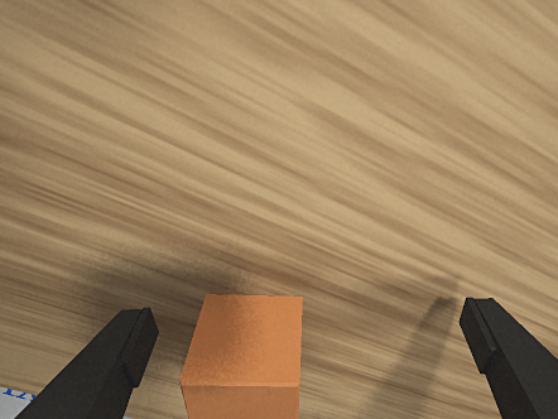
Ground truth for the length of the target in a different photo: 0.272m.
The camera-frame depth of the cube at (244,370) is 0.118m.
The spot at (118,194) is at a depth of 0.122m.
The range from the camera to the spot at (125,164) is 0.116m.
